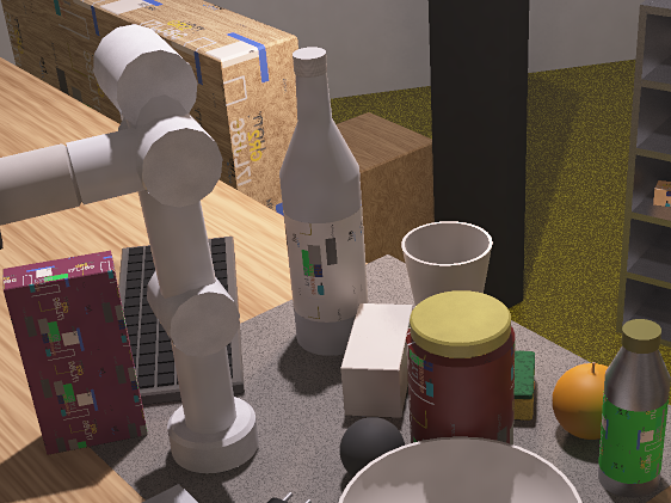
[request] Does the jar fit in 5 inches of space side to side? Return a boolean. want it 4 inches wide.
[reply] True
